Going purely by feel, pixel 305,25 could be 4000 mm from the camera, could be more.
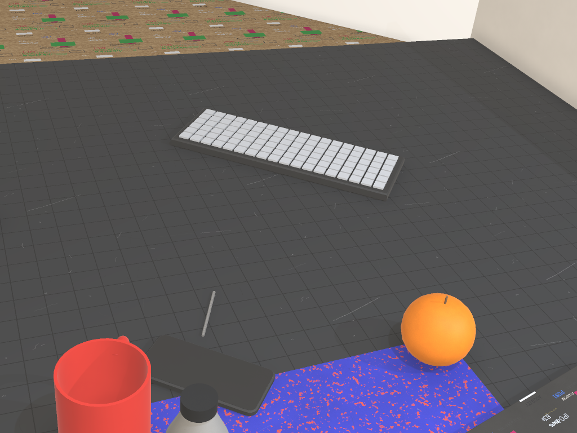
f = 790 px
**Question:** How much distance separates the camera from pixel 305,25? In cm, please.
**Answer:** 421.1cm

